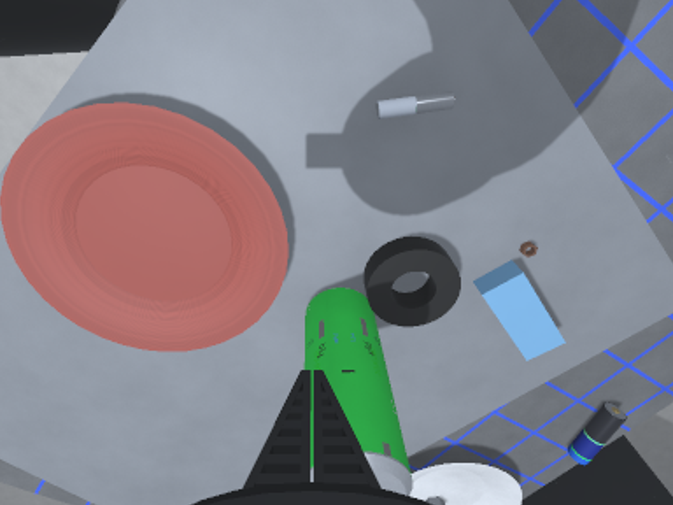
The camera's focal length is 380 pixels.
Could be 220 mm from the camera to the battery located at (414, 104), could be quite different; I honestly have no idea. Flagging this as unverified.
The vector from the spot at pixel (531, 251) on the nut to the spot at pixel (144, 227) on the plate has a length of 275 mm.
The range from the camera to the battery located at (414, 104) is 217 mm.
